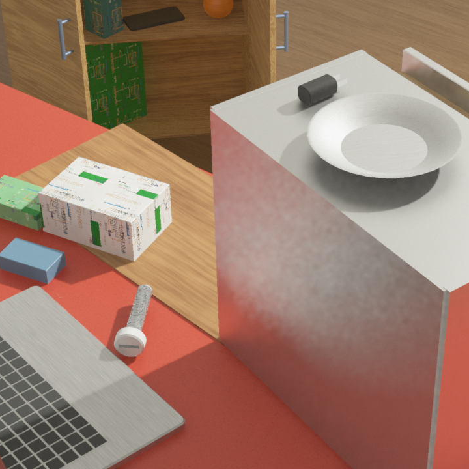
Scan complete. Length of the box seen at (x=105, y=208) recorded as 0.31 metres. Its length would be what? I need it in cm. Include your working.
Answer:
True span = 31.0 cm (as stated)
No estimate is needed, so the answer is 31.0 cm.
